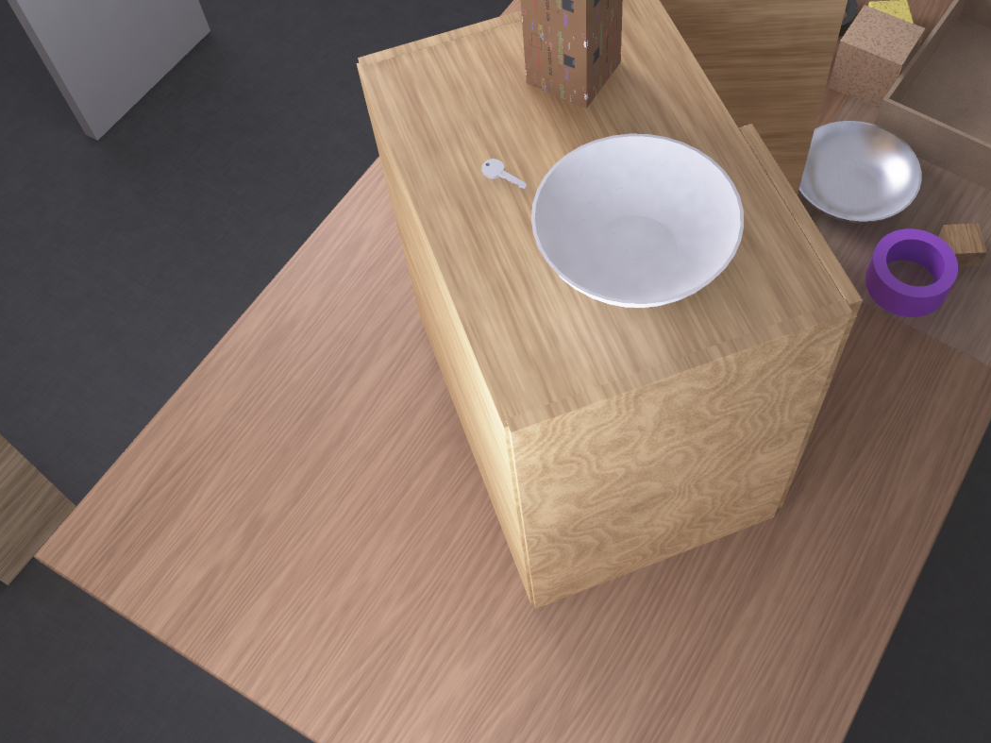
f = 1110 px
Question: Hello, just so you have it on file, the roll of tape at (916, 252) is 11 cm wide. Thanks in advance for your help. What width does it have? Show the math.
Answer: True size ≈ 11.0 cm (from the question)
No estimate is needed, so the answer is 11.0 cm.
